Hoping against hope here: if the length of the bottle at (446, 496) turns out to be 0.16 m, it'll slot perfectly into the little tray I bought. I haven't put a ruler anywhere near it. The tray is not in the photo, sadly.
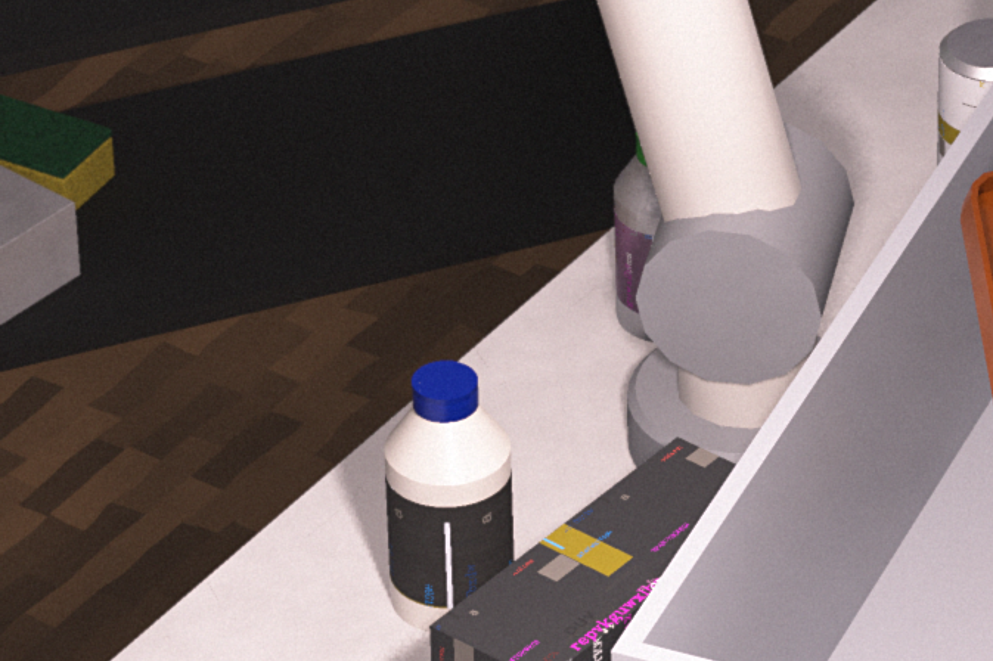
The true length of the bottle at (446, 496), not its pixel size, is 0.12 m.
